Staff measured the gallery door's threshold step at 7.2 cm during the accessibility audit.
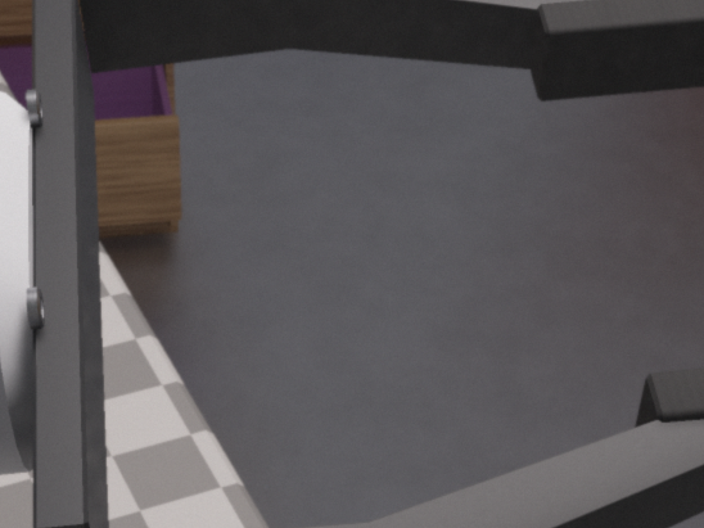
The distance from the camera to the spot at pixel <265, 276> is 198.1 cm.
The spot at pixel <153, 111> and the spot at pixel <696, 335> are 68.6 cm apart.
